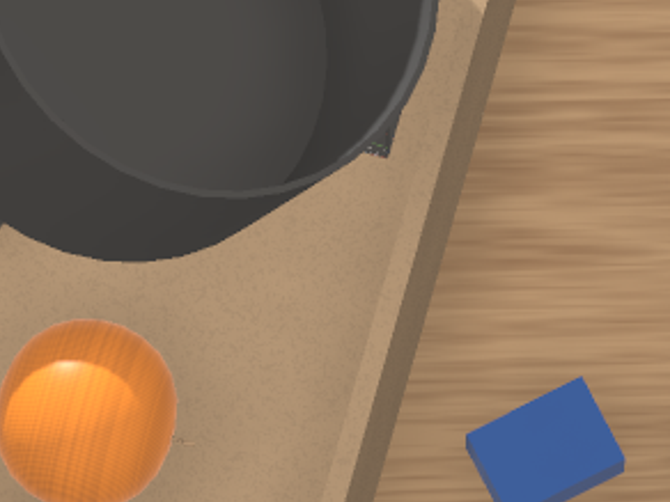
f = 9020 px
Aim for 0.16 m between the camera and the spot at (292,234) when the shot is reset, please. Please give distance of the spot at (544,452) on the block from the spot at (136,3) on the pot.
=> ~0.28 m
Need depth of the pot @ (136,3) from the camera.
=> ~3.72 m
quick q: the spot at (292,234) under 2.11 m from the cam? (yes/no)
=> no
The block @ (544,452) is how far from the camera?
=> ~3.84 m
